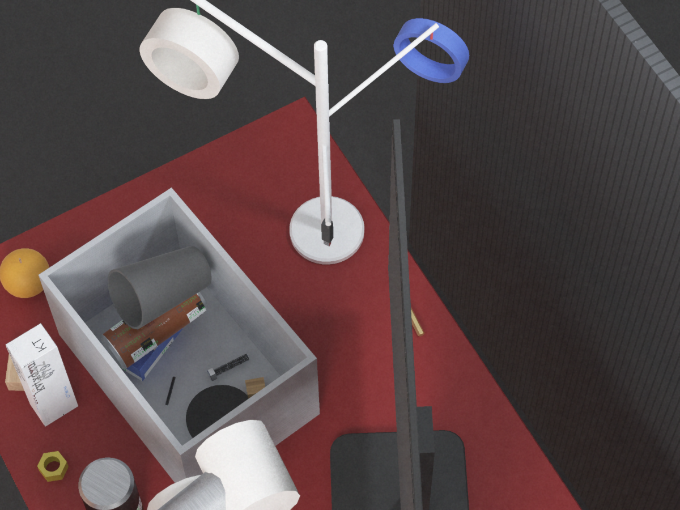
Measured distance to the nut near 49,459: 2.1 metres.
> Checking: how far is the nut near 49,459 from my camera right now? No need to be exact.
2.1 metres.
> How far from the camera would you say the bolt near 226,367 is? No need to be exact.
2.1 metres.
